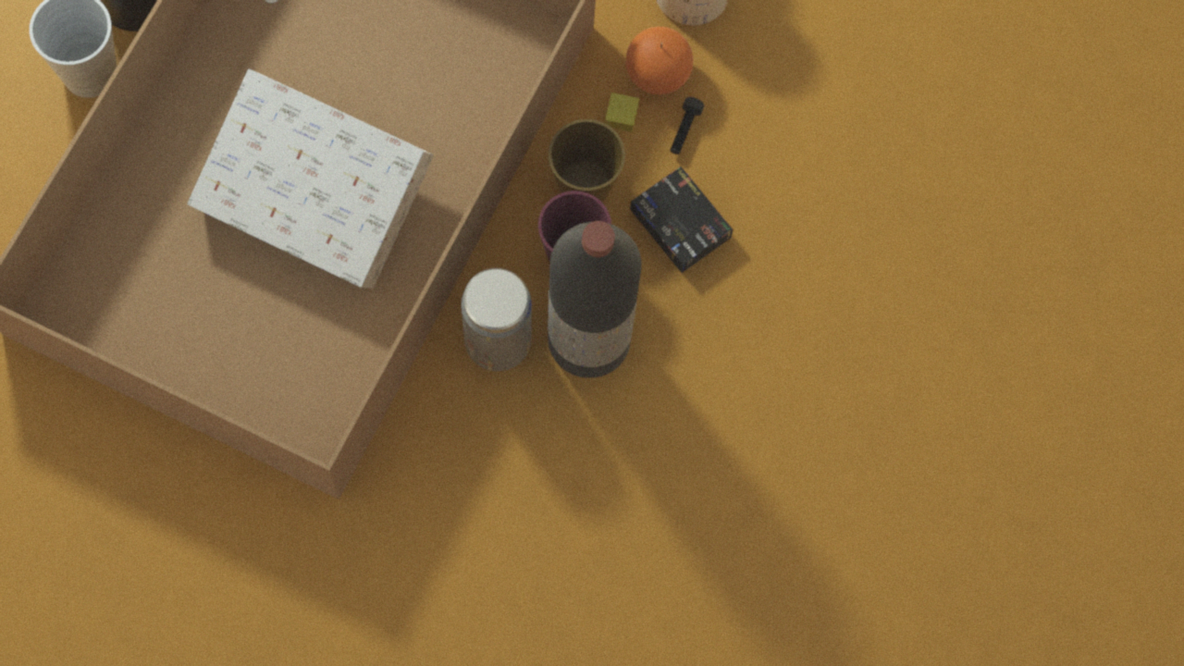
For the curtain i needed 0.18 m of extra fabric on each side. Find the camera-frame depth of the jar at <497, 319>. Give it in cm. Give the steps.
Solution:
Actual size: about 6.9 cm
Opposite edges: (462, 319), (531, 319)
Apparent size = 531 - 462 = 69 px
Focal length: about 2230 px
Distance = focal length * actual size / apparent size = 2230 * 6.9 / 69 = 223.0 cm
